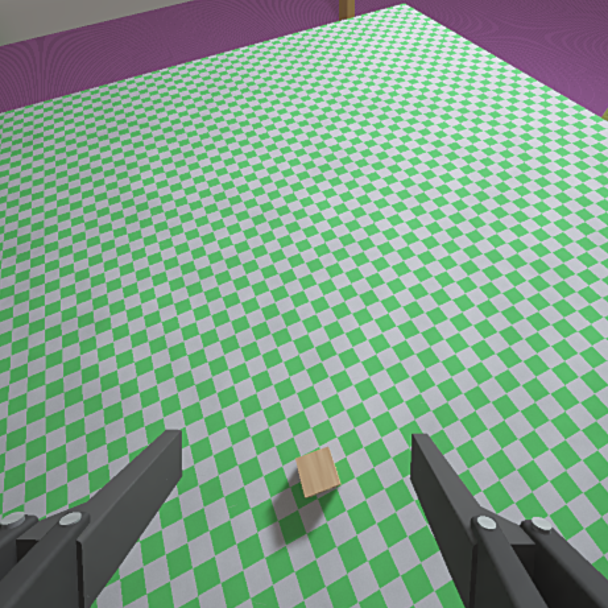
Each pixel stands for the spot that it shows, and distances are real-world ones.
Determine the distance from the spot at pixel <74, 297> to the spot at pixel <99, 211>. The distance is about 13.4 centimetres.
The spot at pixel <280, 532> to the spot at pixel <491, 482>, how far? The distance is about 16.1 centimetres.
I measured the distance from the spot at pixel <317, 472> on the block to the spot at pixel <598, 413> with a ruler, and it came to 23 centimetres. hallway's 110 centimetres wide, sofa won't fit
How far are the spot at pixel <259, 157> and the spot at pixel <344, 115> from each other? It comes to 15.5 centimetres.
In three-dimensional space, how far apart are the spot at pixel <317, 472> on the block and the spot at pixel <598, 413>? It comes to 23 centimetres.
